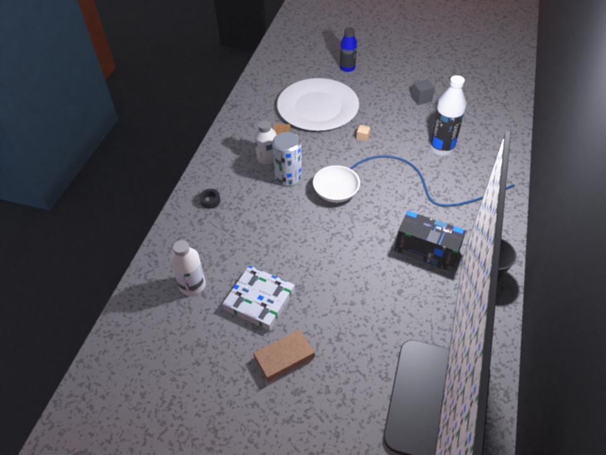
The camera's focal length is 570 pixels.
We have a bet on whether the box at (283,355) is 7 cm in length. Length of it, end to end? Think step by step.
Depth ≈ 107.9 cm
Endpoints: (260, 367), (307, 342)
Span in pixels = √((307 − 260)² + (367 − 342)²) = 53 px
Real span = depth × span in pixels ÷ focal length = 107.9 × 53 ÷ 570 = 10.0 cm
